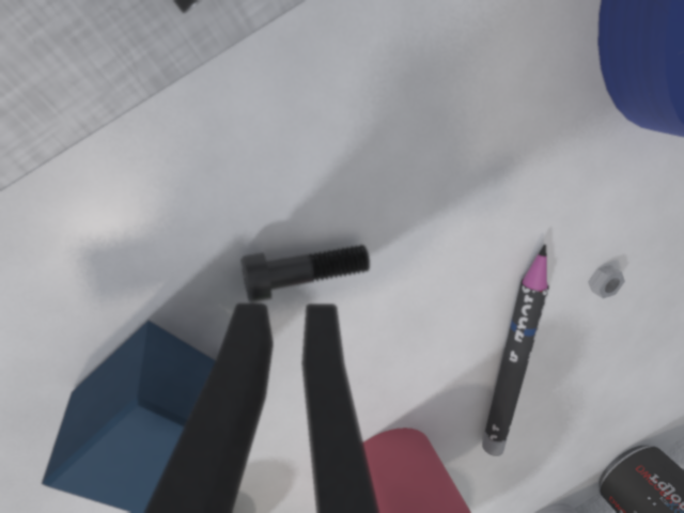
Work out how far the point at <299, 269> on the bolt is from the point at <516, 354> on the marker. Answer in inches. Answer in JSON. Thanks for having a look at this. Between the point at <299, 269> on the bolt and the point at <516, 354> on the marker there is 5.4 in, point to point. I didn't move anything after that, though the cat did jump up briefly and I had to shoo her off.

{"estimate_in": 5.4}

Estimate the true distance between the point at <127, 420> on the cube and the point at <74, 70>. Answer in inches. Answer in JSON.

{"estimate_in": 4.1}

